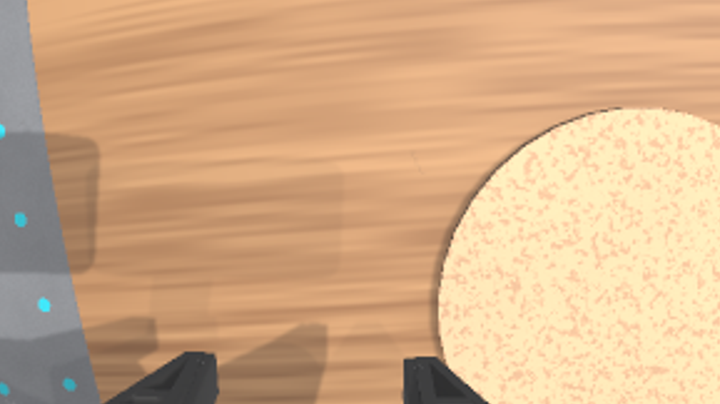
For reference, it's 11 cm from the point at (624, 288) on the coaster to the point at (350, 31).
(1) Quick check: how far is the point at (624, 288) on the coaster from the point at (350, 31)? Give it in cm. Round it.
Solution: 11
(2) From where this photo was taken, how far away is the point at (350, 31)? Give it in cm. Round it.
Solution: 20
